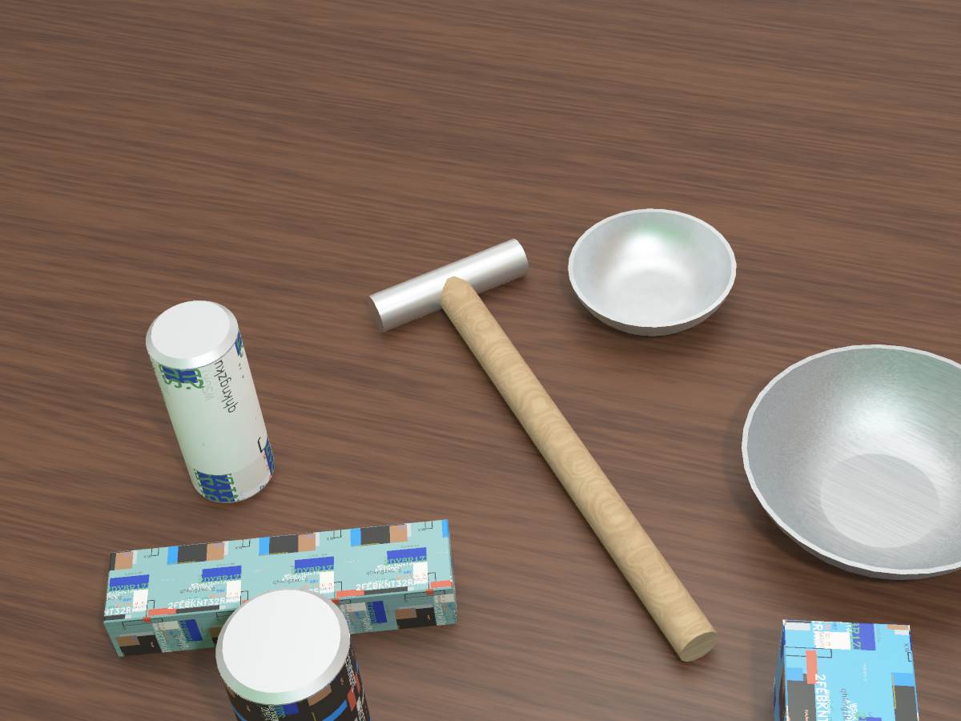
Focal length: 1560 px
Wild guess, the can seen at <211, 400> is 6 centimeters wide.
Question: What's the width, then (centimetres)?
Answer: About 5.1 centimeters.

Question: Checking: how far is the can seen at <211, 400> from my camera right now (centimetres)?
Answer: About 89.7 centimeters.

